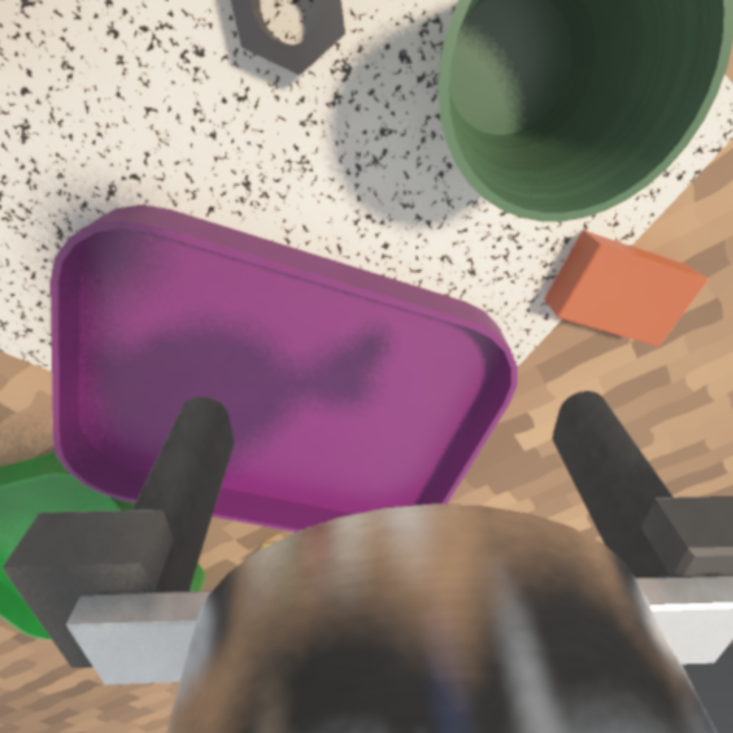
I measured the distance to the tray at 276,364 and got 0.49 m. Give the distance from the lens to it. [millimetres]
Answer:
490
